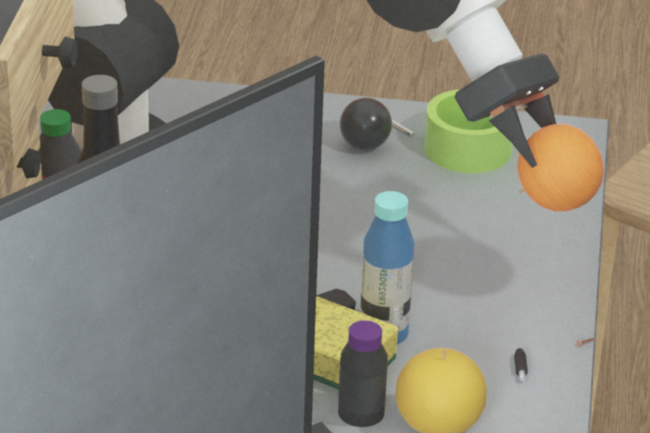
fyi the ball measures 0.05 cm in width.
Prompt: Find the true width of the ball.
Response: Roughly 0.05 metres. The 0.05 cm figure must have the wrong number or unit.

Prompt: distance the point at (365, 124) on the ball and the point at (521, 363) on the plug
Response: approx 0.4 metres

